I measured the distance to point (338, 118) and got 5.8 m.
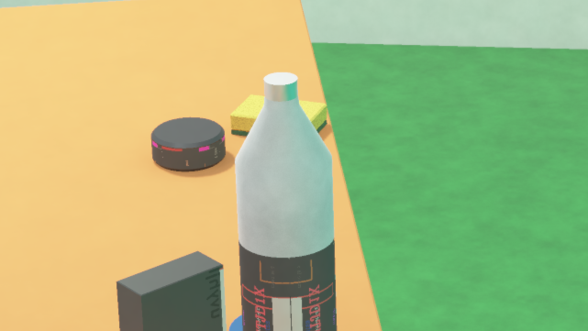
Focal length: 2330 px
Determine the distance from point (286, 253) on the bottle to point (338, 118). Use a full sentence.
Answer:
The vector from point (286, 253) on the bottle to point (338, 118) has a length of 3.46 m.
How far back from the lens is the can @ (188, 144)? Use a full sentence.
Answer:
The z-distance from the camera to the can @ (188, 144) is 2.96 m.
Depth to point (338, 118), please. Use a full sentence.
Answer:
The distance between the lens and point (338, 118) is 5.8 m.
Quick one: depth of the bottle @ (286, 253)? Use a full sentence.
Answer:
The bottle @ (286, 253) is at a depth of 2.35 m.
